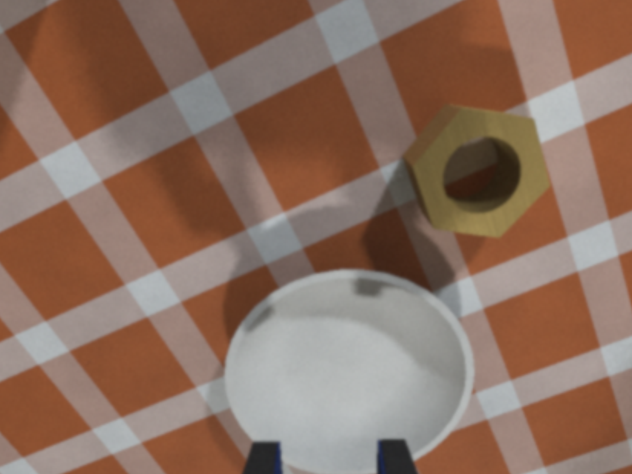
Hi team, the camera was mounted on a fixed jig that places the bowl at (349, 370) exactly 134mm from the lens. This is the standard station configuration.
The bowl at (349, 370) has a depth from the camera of 134mm.
